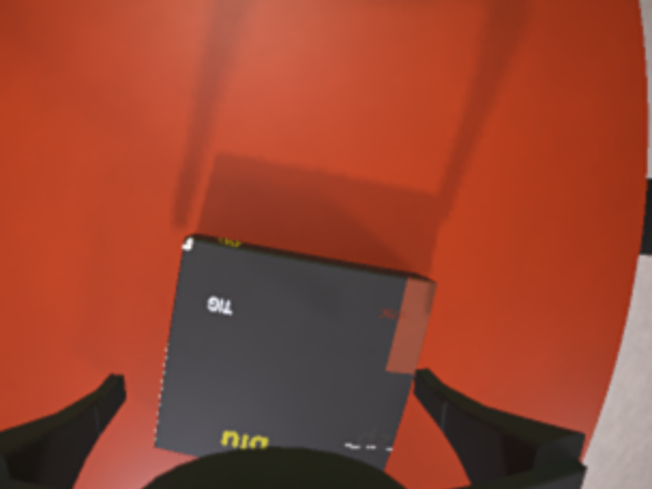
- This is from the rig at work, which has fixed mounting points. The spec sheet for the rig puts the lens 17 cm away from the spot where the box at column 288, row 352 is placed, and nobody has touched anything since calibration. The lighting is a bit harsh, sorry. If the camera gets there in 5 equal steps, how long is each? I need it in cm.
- 3.4 cm
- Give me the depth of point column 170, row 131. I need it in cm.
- 18.1 cm
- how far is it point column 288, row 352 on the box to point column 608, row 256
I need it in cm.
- 18.4 cm
